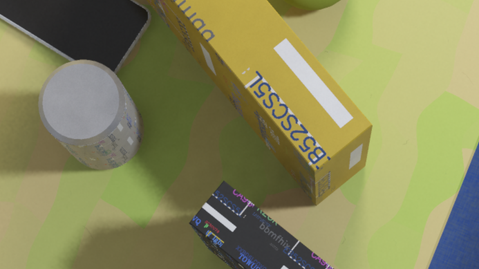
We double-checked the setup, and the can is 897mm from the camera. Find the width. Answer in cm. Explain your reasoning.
Distance ≈ 89.7 cm (given)
Endpoints: (62, 145), (122, 84)
Span in the image = √((122 − 62)² + (145 − 84)²) = 86 px
Focal length ≈ 1400 px
True span = distance × span in the image / focal length = 89.7 × 86 / 1400 = 5.5 cm
